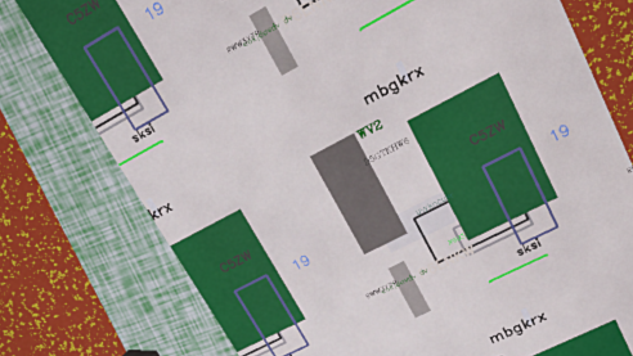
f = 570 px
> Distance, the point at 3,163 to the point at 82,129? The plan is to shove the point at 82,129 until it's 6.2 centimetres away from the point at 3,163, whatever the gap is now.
4.5 centimetres
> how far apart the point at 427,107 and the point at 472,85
2.2 centimetres
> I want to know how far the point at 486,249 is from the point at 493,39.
9.8 centimetres
